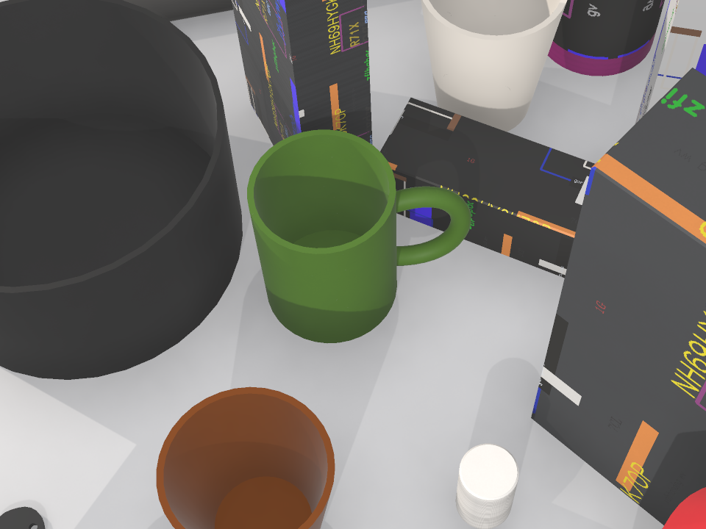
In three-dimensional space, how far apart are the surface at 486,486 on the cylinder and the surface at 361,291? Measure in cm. 11
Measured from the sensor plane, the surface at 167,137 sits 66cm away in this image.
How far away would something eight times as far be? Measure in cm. 528
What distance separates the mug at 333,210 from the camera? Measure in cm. 60.9
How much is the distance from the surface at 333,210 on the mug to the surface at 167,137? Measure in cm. 11.4
